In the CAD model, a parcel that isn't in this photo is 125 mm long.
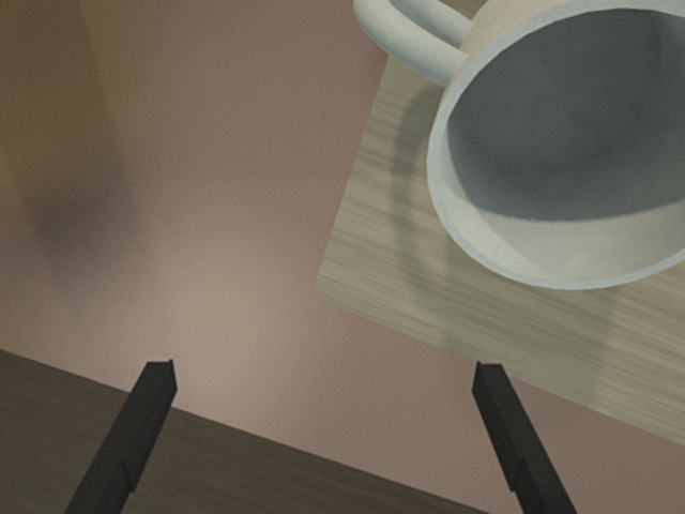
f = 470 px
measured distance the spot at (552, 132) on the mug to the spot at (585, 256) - 71 mm
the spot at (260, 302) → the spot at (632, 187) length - 214 mm
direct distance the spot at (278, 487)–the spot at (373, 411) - 2081 mm
